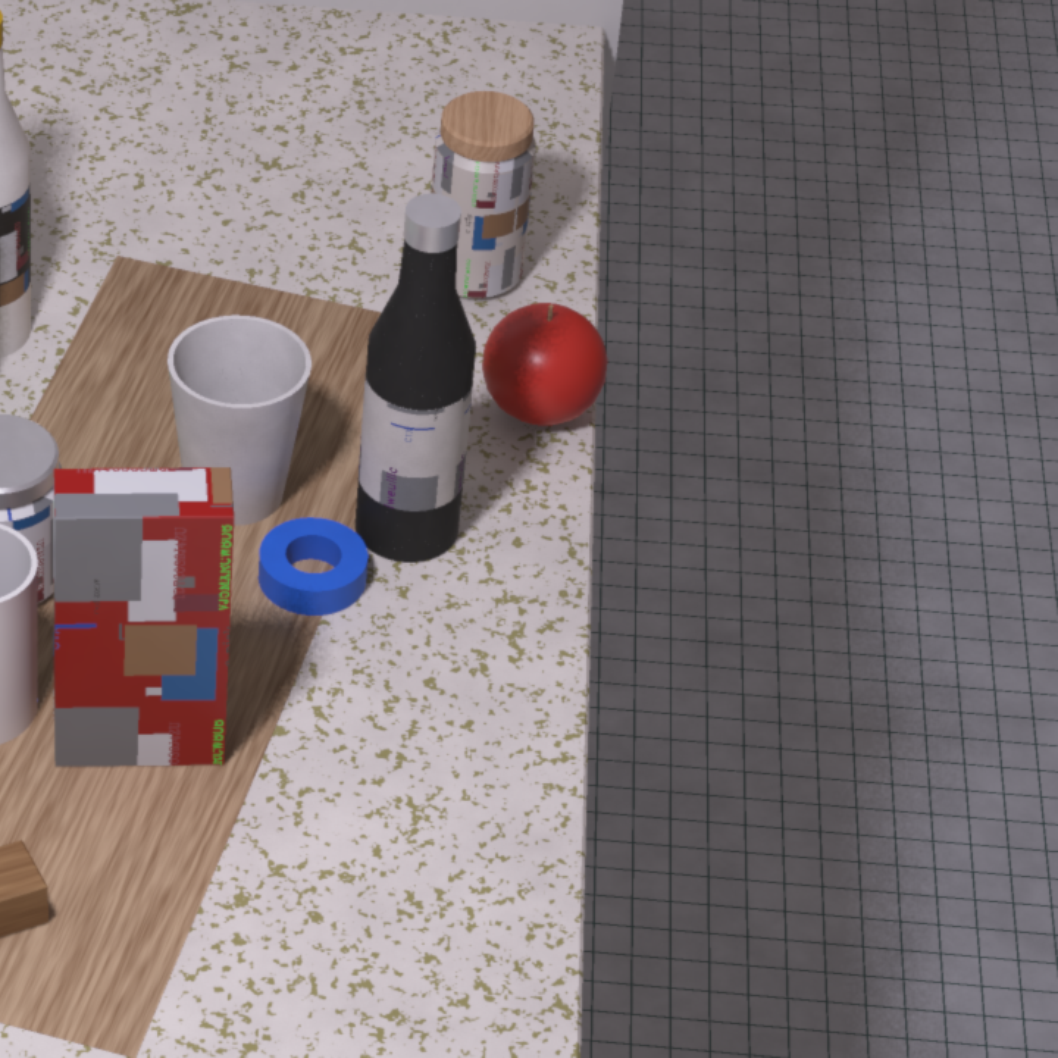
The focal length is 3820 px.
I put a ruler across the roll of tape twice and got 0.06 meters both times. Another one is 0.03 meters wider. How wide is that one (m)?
0.09
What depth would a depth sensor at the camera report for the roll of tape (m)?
2.13
